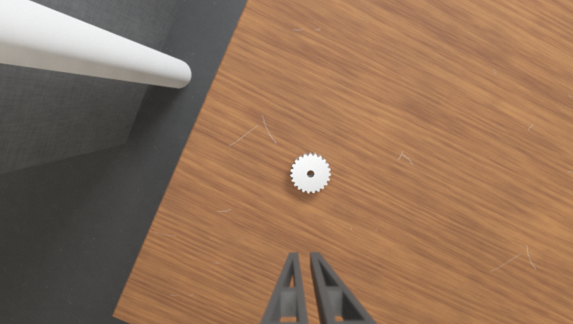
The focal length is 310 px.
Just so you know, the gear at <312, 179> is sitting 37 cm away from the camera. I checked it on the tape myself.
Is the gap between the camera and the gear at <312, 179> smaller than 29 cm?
no

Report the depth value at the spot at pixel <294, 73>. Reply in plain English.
Depth: 36 cm.

